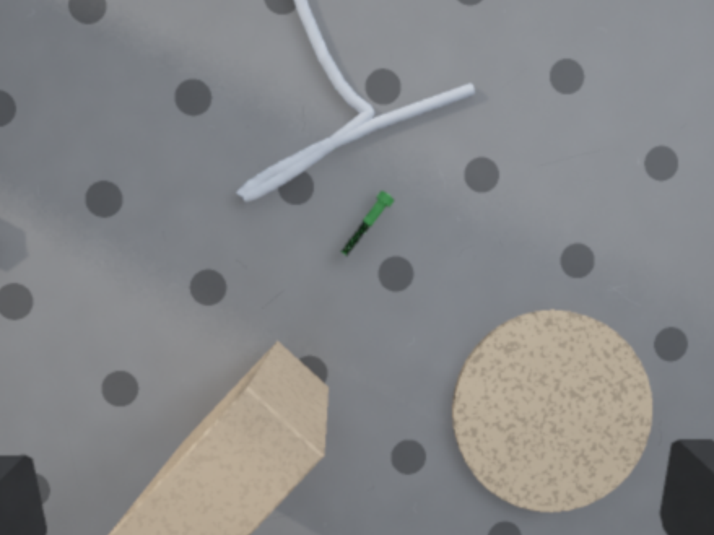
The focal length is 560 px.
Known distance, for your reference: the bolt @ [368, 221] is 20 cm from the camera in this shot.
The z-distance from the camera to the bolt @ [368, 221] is 20 cm.
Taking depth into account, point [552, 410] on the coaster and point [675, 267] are 7.1 cm apart.
